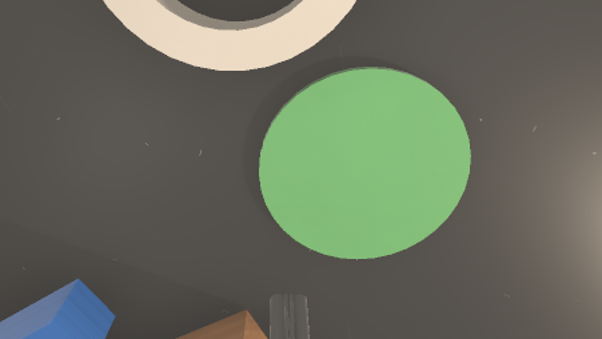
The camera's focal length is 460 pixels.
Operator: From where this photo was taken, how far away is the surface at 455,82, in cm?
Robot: 20.2 centimeters
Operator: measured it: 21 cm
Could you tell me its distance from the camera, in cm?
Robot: 21 centimeters
